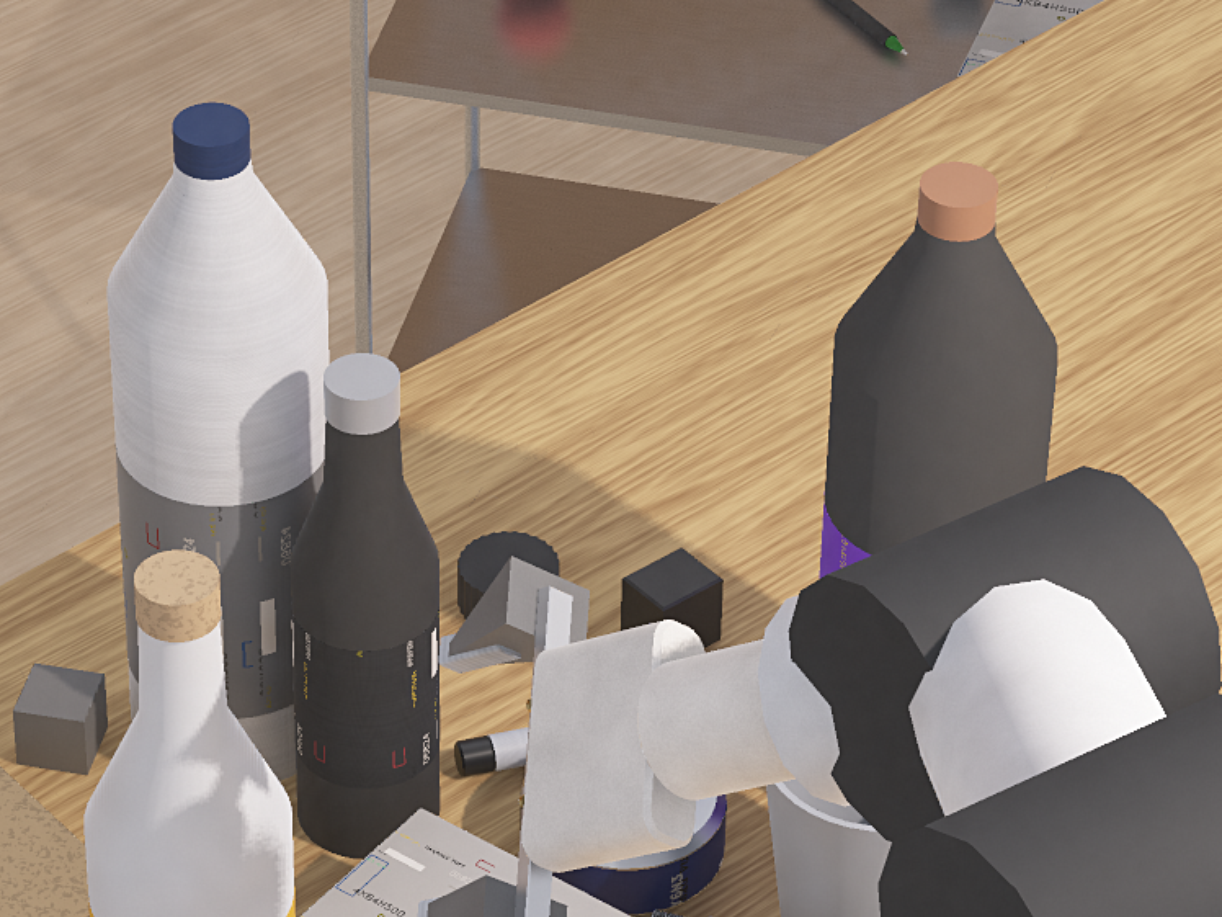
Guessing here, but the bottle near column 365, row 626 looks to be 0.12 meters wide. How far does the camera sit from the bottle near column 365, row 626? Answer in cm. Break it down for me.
True size ≈ 5.9 cm
Edge pixels: (291, 606), (438, 606)
Size in pixels = 438 - 291 = 147 px
Focal length ≈ 4920 px
Distance from the camera = focal length * true size / size in pixels = 4920 * 5.9 / 147 = 197.5 cm
